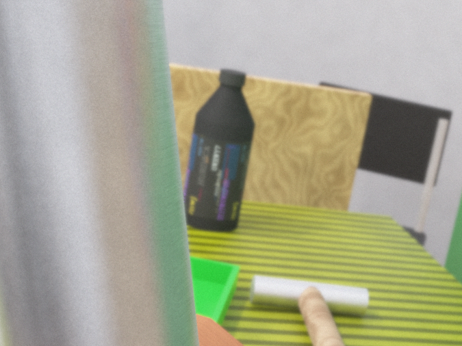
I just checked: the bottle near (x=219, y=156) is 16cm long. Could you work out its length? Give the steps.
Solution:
Physical size = 16.0 cm, as given
Answer: 16.0 cm
